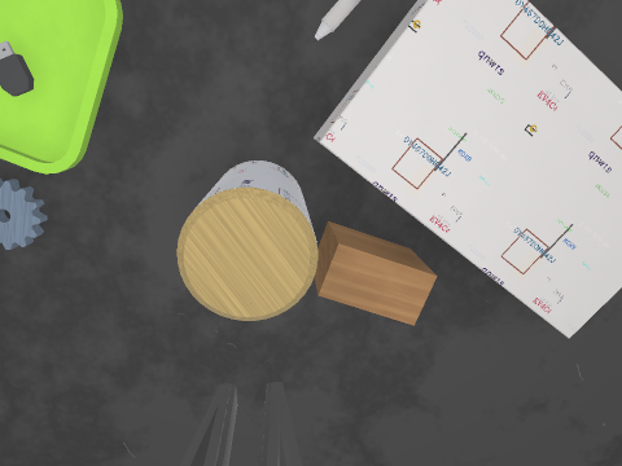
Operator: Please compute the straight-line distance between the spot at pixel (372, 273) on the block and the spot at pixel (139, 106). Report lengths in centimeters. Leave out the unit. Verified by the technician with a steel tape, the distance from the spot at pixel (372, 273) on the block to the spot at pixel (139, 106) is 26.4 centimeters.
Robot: 26.4
